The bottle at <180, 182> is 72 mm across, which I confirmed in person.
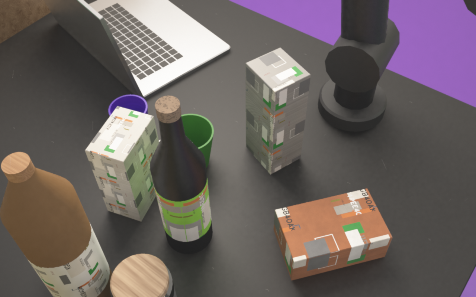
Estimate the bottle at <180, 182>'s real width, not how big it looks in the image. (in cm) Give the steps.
Actual size ≈ 7.2 cm (from the question)
No estimate is needed, so the answer is 7.2 cm.
